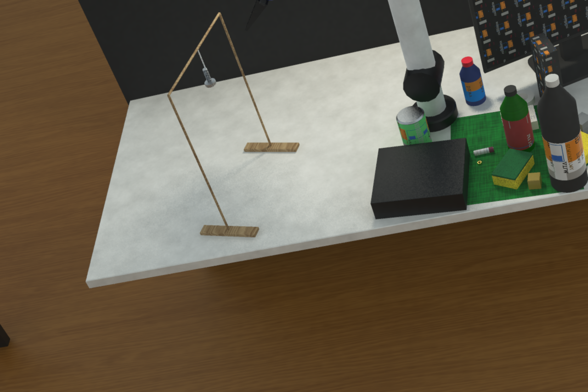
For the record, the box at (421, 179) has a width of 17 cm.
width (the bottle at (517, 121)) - 5 cm
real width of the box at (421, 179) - 17 cm
